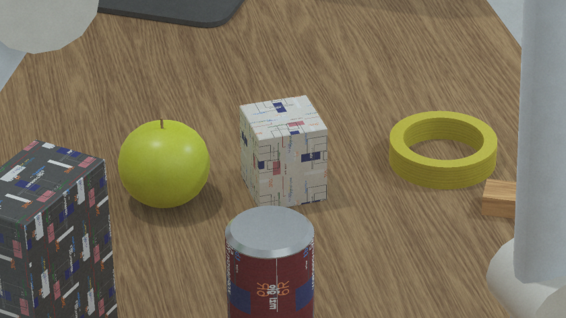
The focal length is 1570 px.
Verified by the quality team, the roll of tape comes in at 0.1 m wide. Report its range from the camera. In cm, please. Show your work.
Physical size ~ 10.0 cm (from the question)
Endpoints: (389, 150), (496, 150)
Apparent size = 496 - 389 = 107 px
Depth = focal length * physical size / apparent size = 1570 * 10.0 / 107 = 146.7 cm
